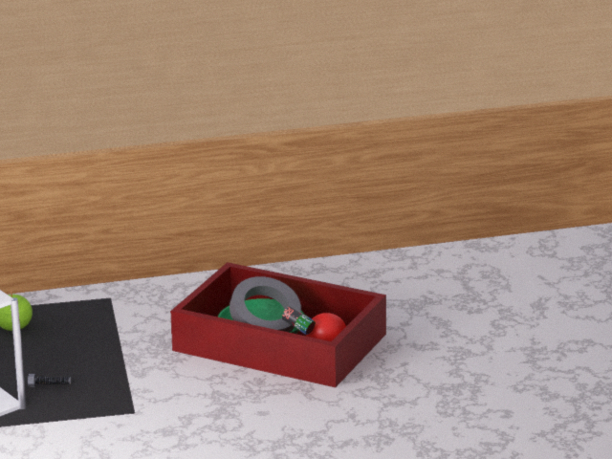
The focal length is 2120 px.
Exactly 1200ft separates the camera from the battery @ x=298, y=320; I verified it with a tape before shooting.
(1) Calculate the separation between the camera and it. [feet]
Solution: Roughly 11.3ft. The 1200ft figure must have the wrong number or unit.
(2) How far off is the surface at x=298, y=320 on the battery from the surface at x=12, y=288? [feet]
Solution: It's about 2.6ft.
